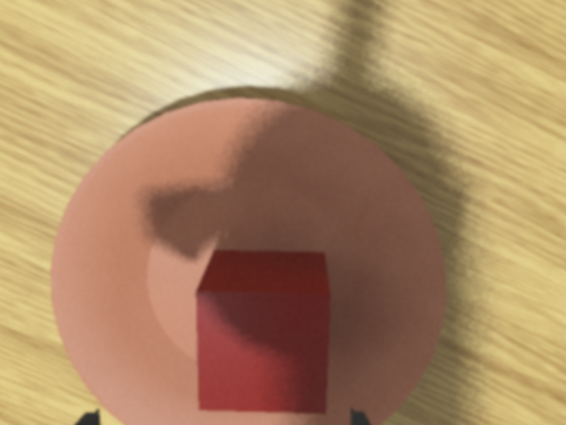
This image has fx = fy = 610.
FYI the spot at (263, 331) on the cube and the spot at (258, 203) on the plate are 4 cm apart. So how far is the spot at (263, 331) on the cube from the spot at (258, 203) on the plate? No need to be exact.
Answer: 4 cm
